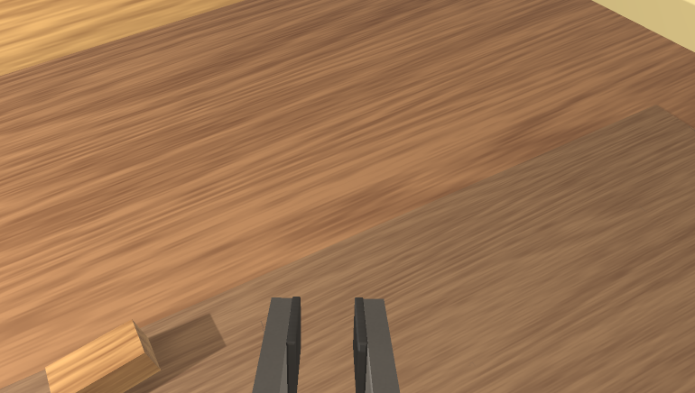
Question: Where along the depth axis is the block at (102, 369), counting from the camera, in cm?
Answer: approximately 21.9 cm

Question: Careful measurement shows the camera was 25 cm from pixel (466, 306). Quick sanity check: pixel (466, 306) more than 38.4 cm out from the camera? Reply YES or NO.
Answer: NO

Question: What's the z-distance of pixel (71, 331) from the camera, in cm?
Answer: approximately 25.8 cm

